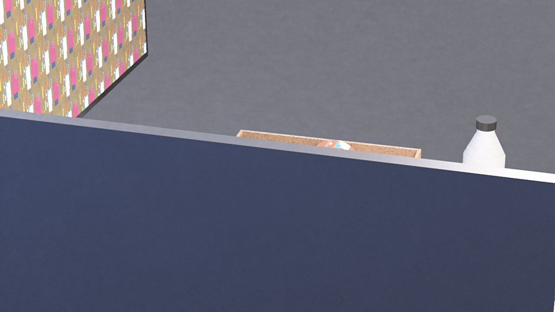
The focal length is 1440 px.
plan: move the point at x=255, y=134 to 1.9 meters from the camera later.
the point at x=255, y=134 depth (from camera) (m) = 2.36
